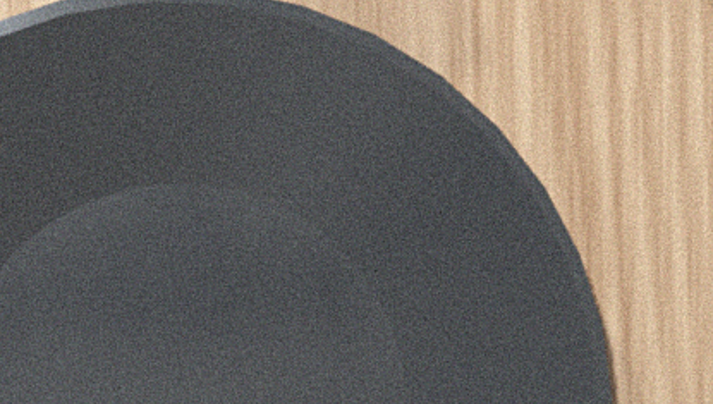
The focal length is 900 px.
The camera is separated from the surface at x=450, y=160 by 19.6 cm.
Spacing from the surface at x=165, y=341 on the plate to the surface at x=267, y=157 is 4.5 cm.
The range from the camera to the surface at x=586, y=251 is 20.8 cm.
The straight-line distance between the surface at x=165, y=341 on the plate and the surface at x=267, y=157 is 4.5 cm.
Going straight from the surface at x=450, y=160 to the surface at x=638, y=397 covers 7.6 cm.
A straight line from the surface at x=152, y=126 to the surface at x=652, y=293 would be 11.8 cm long.
